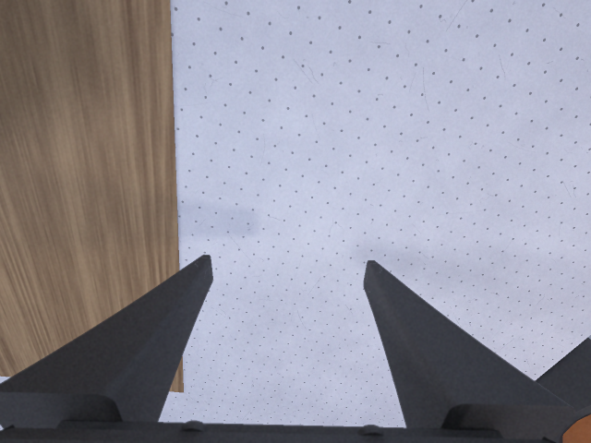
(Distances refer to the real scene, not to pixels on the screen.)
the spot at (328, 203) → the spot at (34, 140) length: 160 mm
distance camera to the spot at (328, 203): 158 mm
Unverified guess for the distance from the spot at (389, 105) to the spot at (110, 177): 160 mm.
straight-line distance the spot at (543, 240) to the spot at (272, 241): 171 mm
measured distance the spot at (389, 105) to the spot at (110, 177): 154 mm
